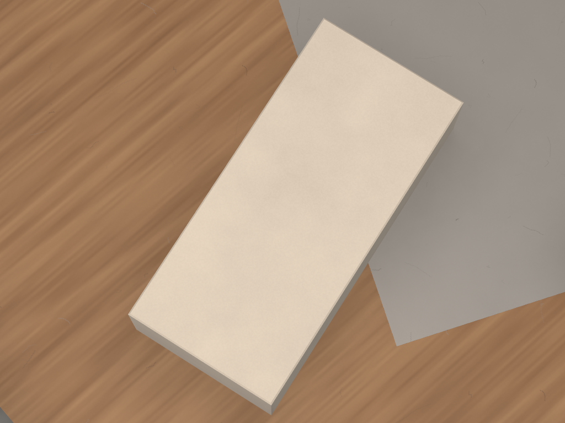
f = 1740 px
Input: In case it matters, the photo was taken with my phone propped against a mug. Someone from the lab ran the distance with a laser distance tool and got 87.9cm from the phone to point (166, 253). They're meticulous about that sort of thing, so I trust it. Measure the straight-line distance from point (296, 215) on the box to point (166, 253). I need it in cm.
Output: around 8.5 centimetres
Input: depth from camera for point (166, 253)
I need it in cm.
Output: 87.9 centimetres
